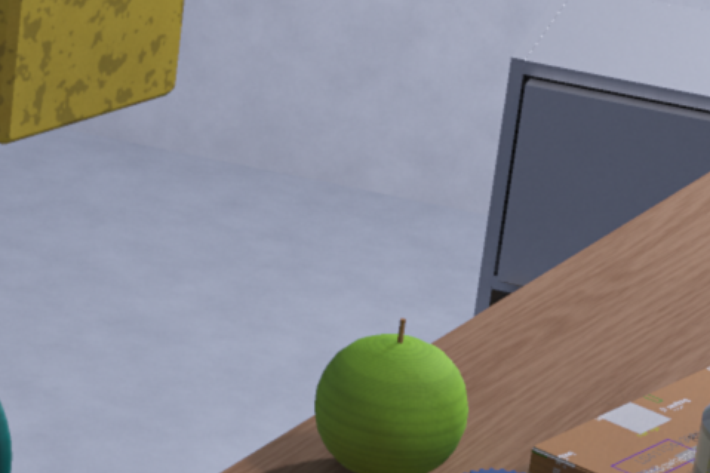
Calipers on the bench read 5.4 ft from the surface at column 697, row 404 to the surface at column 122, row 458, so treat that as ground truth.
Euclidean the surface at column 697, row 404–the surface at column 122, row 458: 5.4 ft
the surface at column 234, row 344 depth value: 10.3 ft
